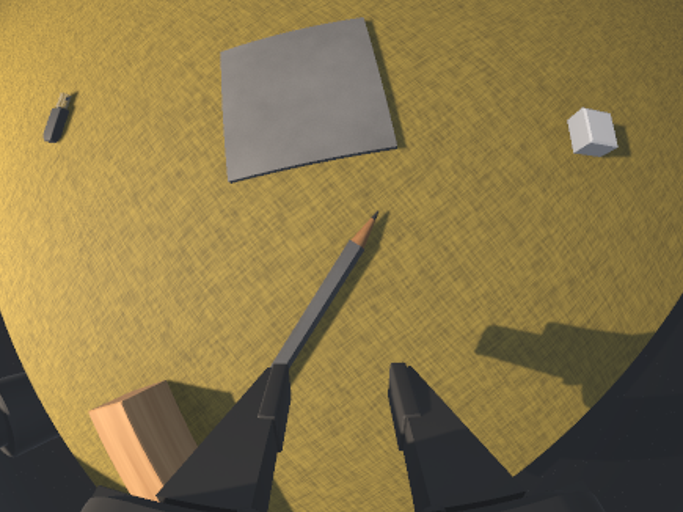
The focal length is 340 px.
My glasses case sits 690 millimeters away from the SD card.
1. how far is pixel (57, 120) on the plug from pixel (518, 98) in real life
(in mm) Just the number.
371
